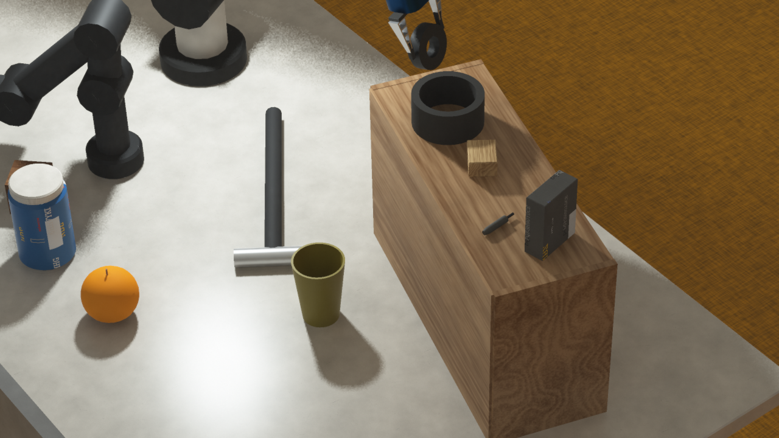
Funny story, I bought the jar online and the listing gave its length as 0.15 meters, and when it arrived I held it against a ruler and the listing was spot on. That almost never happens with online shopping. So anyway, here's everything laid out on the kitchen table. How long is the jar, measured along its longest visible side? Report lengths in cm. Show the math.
Real span = 15.0 cm (as stated)
Answer: 15.0 cm
